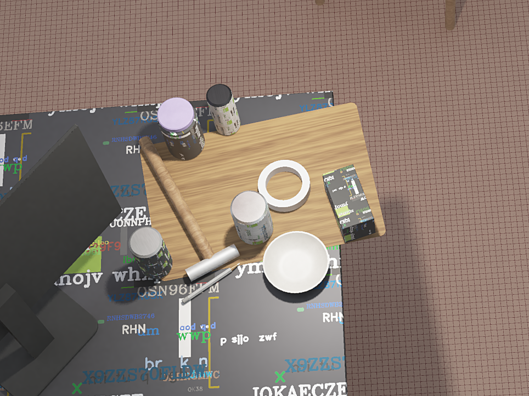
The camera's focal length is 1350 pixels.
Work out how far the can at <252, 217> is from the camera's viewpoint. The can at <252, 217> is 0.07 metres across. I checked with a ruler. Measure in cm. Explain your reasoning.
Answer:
True size: about 7.0 cm (as stated)
Edge pixels: (234, 223), (269, 211)
Size in the image = sqrt((269 - 234)^2 + (223 - 211)^2) = 37 px
Distance = focal length * true size / size in the image = 1350 * 7.0 / 37 = 255.4 cm
